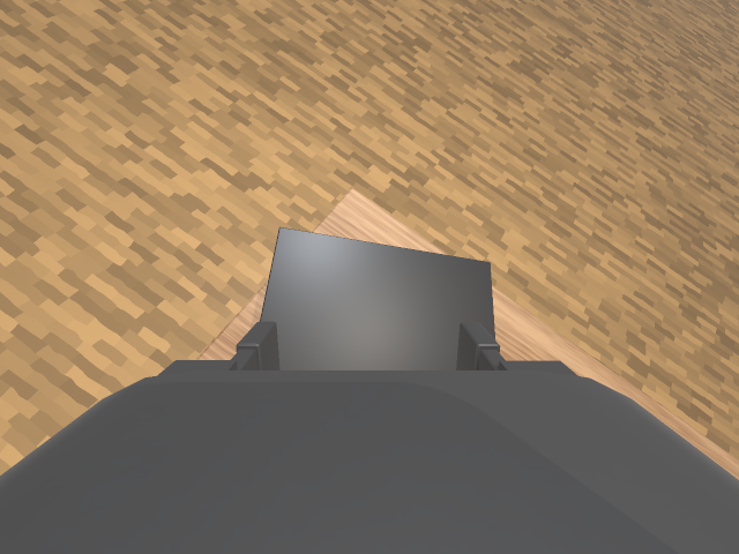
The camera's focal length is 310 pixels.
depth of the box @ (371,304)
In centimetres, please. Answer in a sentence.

The depth of the box @ (371,304) is 19 cm.

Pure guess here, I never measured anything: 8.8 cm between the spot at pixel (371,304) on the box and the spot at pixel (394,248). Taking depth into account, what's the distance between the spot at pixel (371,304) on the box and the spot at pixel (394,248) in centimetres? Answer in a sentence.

Going straight from the spot at pixel (371,304) on the box to the spot at pixel (394,248) covers 4.2 cm.

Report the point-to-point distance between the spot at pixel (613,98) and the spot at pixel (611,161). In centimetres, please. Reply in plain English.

Straight-line distance, the spot at pixel (613,98) to the spot at pixel (611,161): 45.2 cm.

